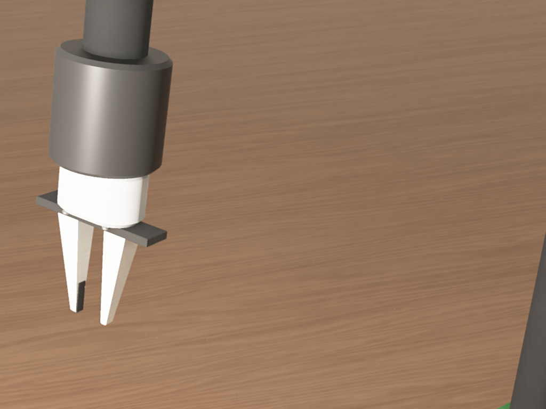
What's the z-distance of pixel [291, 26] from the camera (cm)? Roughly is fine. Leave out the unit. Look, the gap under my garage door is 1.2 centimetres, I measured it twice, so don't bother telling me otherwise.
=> 222
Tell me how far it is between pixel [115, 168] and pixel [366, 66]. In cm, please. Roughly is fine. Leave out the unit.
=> 143
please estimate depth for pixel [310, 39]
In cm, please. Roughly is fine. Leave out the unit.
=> 213
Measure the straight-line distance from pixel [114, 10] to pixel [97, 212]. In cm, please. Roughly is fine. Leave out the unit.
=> 13
